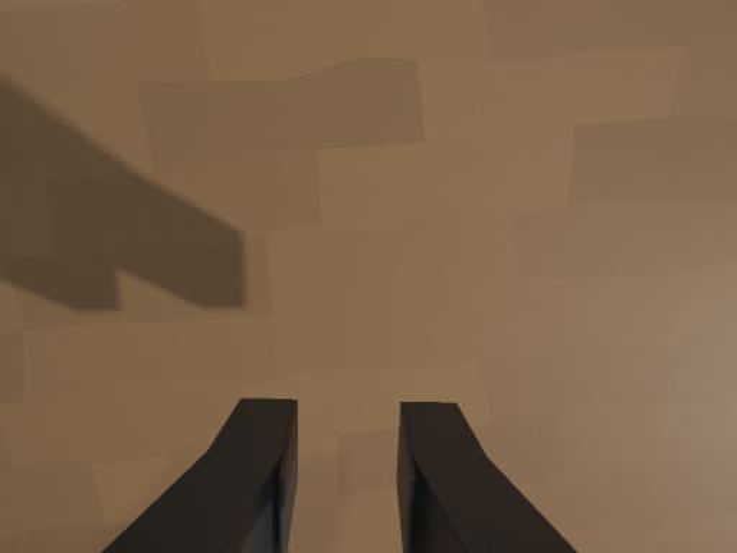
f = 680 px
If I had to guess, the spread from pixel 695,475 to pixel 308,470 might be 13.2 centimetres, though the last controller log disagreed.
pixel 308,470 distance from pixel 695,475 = 8.8 centimetres.
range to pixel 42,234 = 12.8 centimetres.
